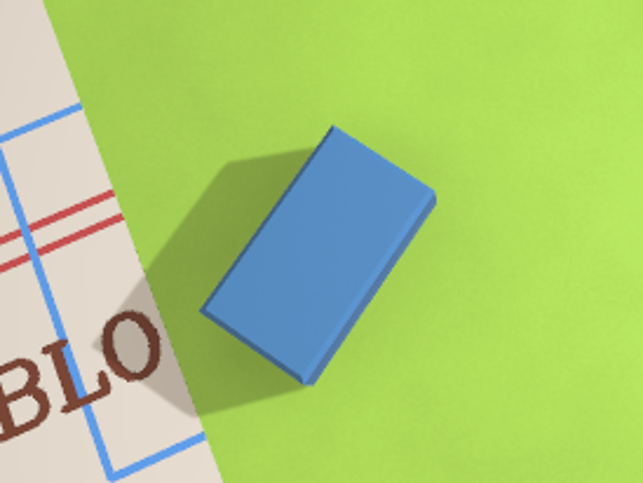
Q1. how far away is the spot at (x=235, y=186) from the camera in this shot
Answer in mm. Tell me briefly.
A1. The spot at (x=235, y=186) sits 195 mm from the camera.

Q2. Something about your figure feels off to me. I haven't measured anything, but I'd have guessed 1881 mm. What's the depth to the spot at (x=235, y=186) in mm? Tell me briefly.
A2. The spot at (x=235, y=186) sits 195 mm from the camera.

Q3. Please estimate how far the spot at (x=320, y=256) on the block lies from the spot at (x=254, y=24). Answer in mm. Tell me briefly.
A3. The spot at (x=320, y=256) on the block and the spot at (x=254, y=24) are 56 mm apart.

